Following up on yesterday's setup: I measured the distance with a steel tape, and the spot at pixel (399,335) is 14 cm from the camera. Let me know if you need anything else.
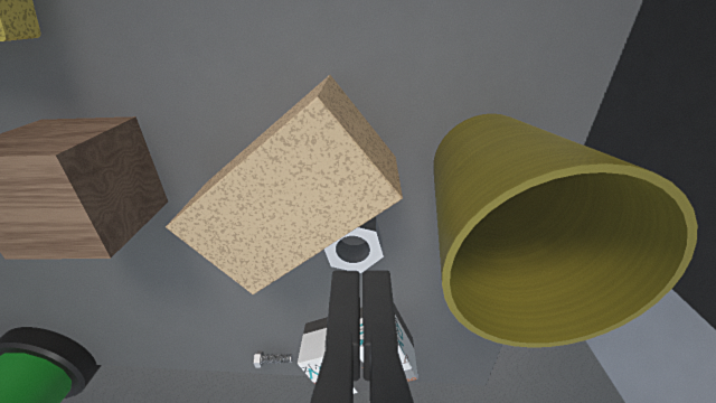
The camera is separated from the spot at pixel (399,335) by 14 cm.
